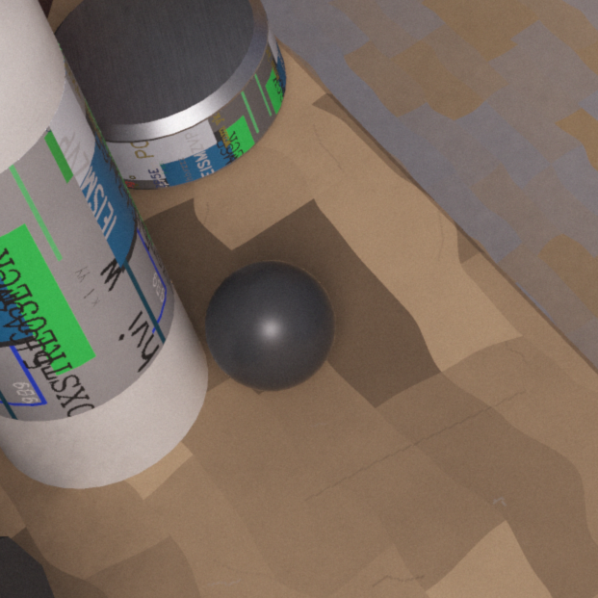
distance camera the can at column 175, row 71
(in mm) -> 834 millimetres
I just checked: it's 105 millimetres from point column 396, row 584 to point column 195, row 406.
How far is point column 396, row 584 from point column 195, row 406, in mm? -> 105 millimetres
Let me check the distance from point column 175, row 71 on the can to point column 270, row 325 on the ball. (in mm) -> 134 millimetres
